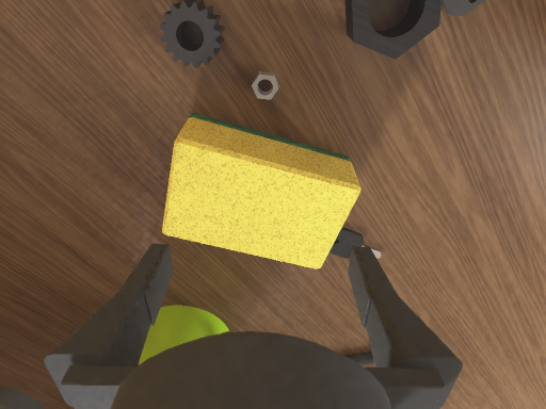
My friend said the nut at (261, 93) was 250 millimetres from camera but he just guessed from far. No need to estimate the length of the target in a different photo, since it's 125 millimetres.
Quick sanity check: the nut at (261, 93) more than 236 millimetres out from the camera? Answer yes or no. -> no
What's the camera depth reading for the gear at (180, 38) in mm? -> 170
